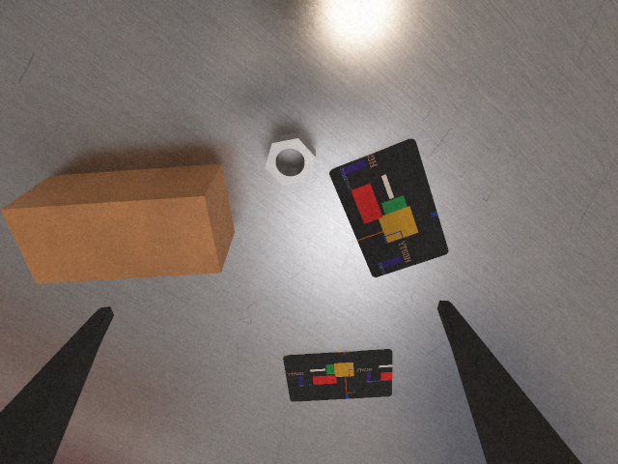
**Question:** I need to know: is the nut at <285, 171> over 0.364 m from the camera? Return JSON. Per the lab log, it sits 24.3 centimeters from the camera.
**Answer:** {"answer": false}

